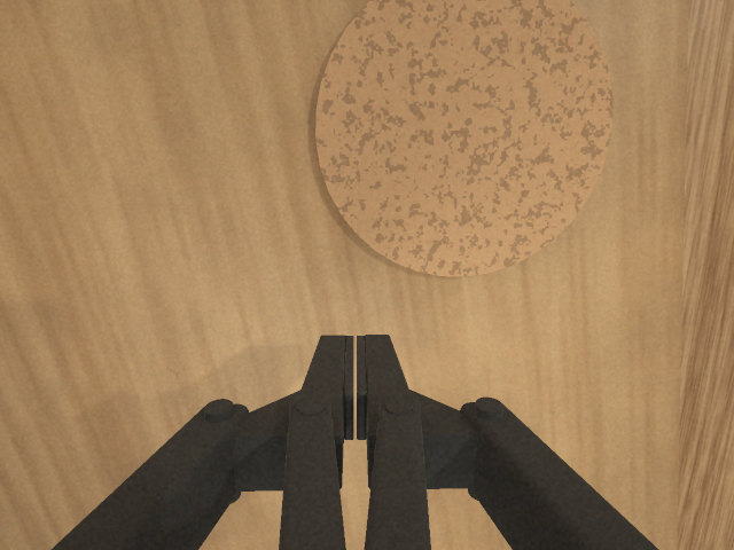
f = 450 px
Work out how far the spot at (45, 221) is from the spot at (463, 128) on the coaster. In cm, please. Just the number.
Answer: 12.7
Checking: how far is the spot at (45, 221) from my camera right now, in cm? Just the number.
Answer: 13.4
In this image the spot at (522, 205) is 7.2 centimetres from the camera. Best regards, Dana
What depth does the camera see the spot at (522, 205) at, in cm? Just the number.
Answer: 7.2
